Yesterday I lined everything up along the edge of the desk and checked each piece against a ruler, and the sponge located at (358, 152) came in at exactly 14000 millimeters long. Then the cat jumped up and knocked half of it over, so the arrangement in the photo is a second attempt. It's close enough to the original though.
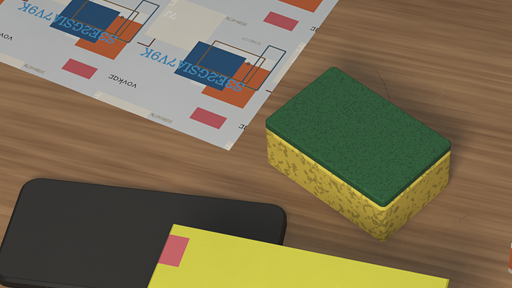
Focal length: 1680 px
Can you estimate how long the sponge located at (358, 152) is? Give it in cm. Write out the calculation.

14000 millimeters can't be right, so I'll go by the picture.
Distance ≈ 91.4 cm
Edges: (287, 101), (429, 201)
Size in pixels = √((429 - 287)² + (201 - 101)²) = 174 px
Actual size = distance × size in pixels / focal length = 91.4 × 174 / 1680 = 9.5 cm
